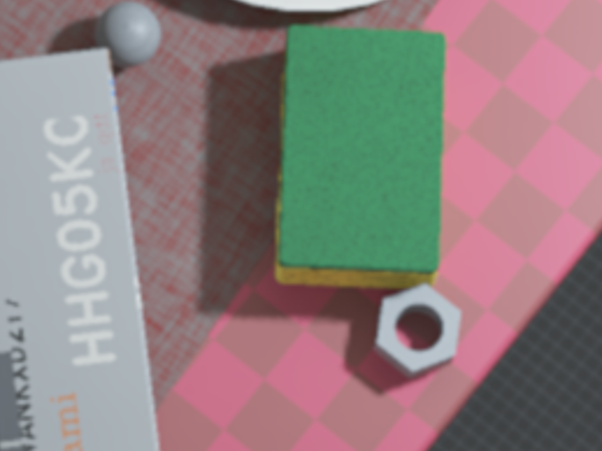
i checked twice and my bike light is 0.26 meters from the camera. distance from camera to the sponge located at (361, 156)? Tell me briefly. Close to 1.63 meters.
